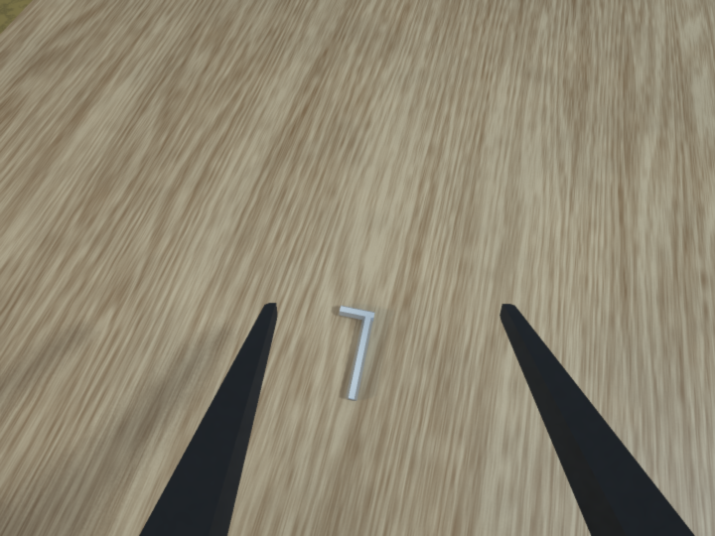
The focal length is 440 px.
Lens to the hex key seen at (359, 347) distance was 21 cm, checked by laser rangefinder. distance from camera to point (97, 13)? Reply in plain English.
The camera depth at point (97, 13) is 31.9 cm.
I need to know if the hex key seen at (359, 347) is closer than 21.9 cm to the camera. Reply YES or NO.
YES
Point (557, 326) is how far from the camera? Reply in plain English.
Along the camera's viewing axis, point (557, 326) is 22.2 cm out.
